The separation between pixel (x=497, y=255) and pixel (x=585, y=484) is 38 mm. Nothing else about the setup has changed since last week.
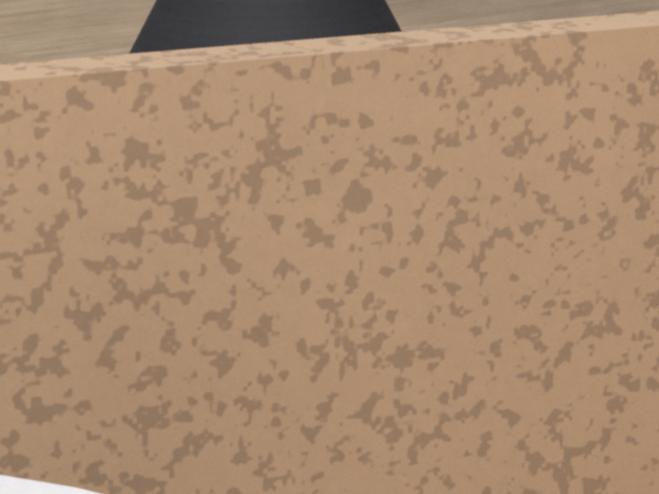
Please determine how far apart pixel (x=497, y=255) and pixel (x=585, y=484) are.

The 3D distance between pixel (x=497, y=255) and pixel (x=585, y=484) comes to 38 mm.

